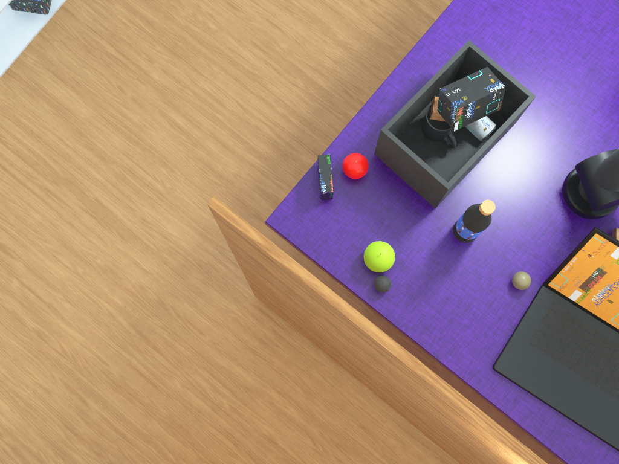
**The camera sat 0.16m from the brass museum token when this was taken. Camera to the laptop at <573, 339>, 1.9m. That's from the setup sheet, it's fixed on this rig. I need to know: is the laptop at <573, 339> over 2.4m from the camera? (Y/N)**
N

